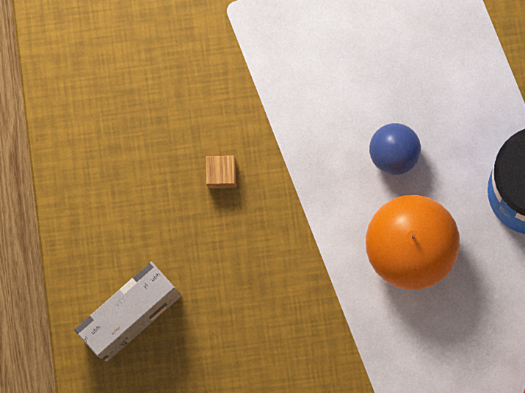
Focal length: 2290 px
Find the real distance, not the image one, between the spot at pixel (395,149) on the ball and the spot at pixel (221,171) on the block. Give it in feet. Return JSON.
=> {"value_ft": 0.5}
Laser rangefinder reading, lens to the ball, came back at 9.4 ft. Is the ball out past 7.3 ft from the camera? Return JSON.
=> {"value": true}
